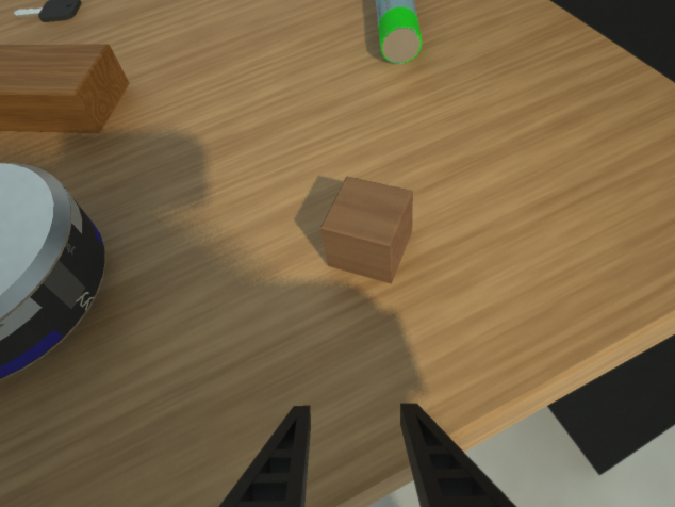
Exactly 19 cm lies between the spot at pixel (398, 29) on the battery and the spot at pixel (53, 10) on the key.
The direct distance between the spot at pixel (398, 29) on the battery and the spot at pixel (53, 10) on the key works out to 19 cm.
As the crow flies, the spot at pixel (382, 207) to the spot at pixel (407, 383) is 5 cm.
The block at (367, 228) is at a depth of 14 cm.
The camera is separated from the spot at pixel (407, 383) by 14 cm.
